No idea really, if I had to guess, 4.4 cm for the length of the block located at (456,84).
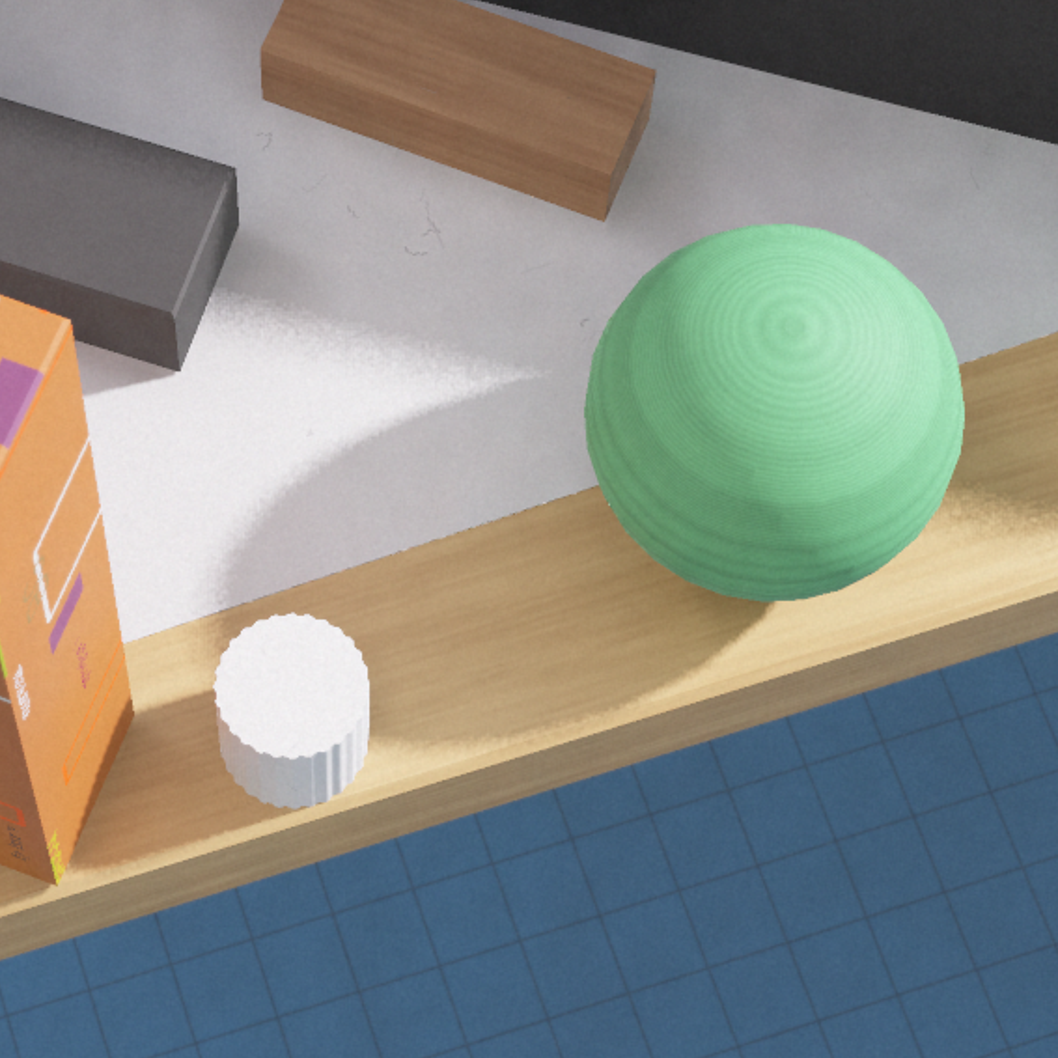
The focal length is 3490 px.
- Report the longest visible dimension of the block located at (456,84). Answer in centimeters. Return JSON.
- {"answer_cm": 7.7}
